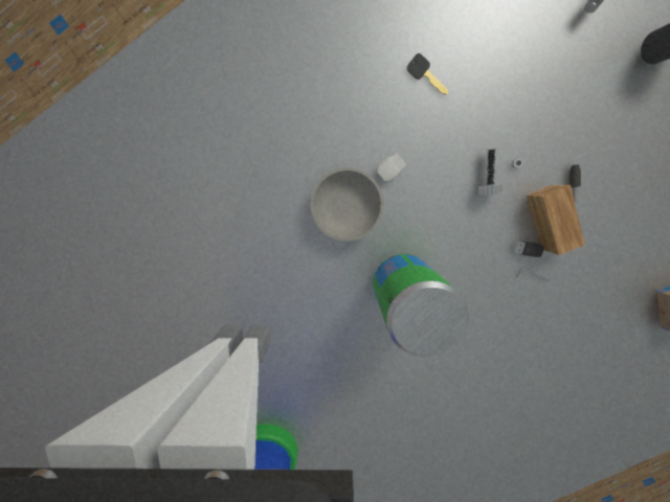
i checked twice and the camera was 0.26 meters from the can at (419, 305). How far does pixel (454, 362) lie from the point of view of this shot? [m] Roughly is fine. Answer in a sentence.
Measured from the camera, pixel (454, 362) is 0.4 meters away.

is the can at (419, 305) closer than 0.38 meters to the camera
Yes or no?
yes

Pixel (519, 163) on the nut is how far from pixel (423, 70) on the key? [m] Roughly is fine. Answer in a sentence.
In the real scene, pixel (423, 70) on the key and pixel (519, 163) on the nut are separated by 0.15 meters, point to point.

